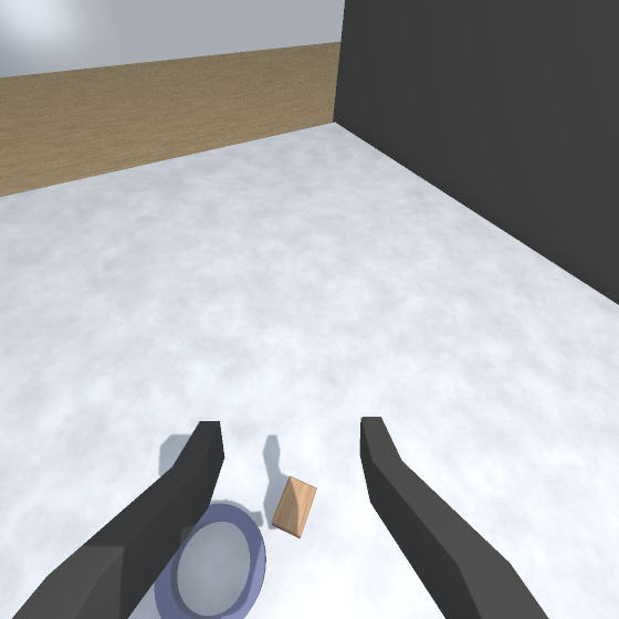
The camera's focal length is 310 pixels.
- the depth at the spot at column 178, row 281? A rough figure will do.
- 57 centimeters
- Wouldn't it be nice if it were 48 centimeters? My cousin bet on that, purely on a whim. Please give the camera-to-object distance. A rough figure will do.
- 57 centimeters
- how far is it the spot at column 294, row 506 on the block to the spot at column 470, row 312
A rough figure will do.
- 43 centimeters
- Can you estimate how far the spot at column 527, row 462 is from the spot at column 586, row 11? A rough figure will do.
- 67 centimeters
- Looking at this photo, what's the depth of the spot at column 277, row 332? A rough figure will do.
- 51 centimeters
